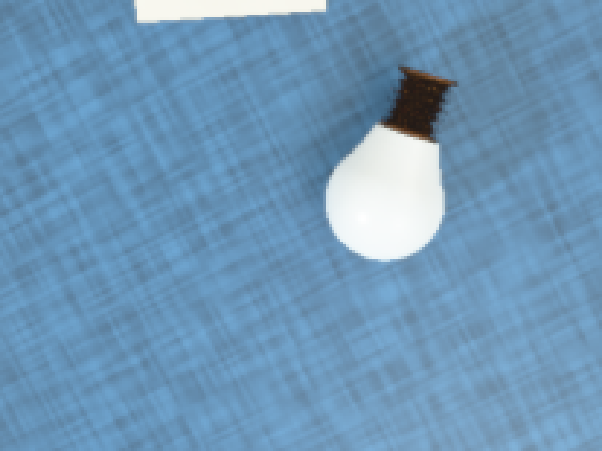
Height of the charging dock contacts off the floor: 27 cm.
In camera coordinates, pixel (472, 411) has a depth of 32.4 cm.
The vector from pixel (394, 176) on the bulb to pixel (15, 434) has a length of 13.5 cm.
